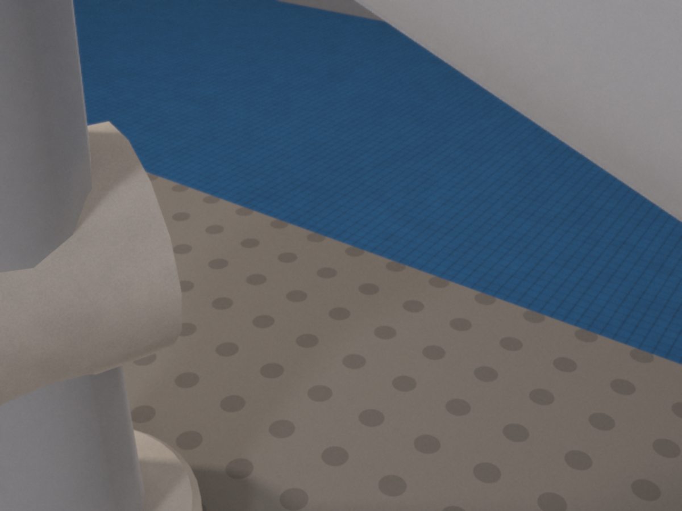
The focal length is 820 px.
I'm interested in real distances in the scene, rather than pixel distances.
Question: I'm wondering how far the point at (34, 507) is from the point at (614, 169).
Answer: 0.294 m

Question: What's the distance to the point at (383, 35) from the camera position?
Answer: 3.523 m

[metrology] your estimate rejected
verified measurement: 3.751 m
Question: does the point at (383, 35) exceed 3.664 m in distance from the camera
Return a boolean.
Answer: True

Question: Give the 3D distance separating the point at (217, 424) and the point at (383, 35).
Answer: 3.405 m

